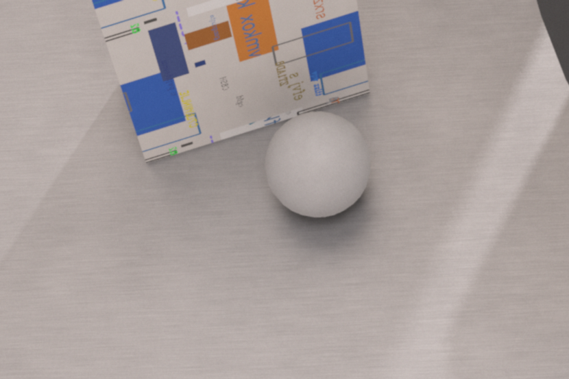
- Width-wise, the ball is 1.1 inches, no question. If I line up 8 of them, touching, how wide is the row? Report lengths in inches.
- 8.8 inches
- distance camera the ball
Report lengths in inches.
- 22.5 inches
